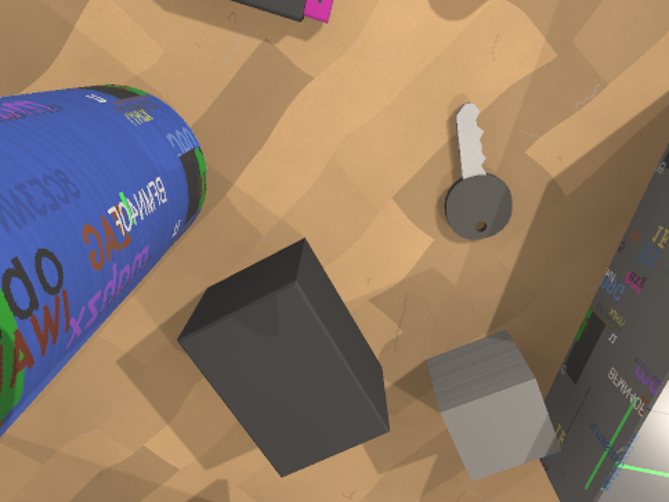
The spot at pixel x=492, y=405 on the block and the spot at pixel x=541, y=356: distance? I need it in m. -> Roughly 0.043 meters.
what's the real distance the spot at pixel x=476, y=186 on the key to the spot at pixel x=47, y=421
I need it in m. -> Roughly 0.193 meters.
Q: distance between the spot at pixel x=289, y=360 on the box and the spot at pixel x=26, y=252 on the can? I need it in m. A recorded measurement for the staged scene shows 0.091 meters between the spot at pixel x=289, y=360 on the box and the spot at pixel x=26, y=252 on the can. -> 0.091 meters.
